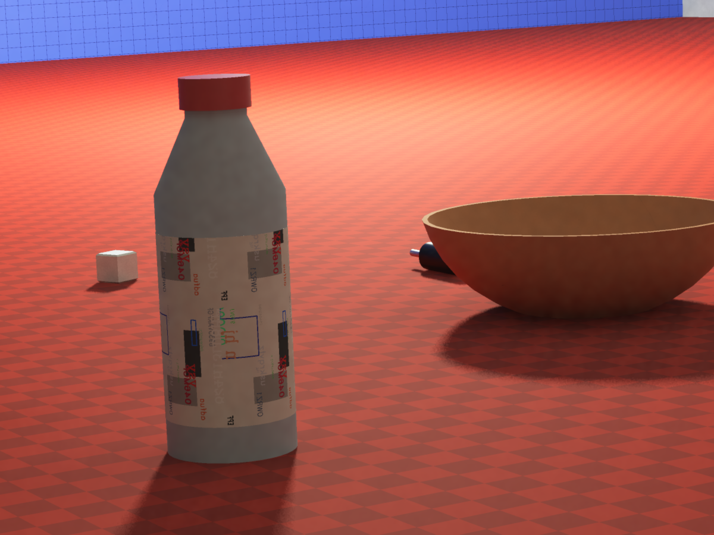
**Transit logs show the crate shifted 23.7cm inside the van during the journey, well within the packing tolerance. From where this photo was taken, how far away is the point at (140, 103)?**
Roughly 296.9cm.

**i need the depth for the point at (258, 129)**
Roughly 248.4cm.

